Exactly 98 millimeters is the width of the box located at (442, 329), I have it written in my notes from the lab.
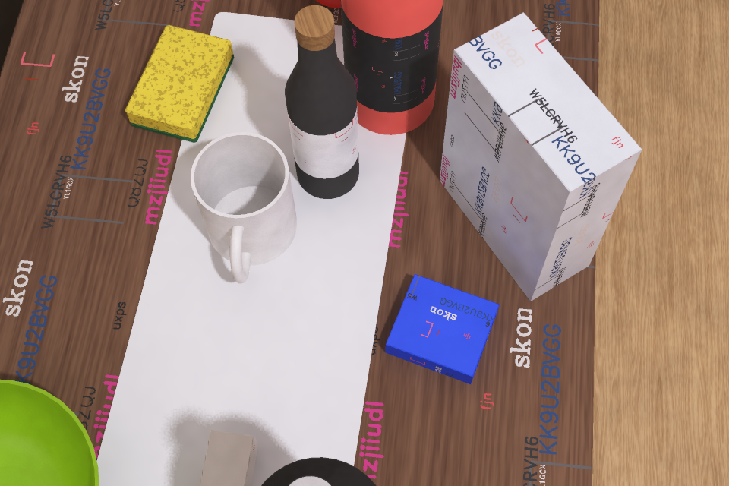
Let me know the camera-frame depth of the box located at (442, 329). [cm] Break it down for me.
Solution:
True size = 9.8 cm (given)
Edge pixels: (399, 312), (484, 344)
Size in pixels = sqrt((484 - 399)**2 + (344 - 312)**2) = 91 px
Focal length ~ 1020 px
Distance from the camera = focal length * true size / size in pixels = 1020 * 9.8 / 91 = 109.8 cm
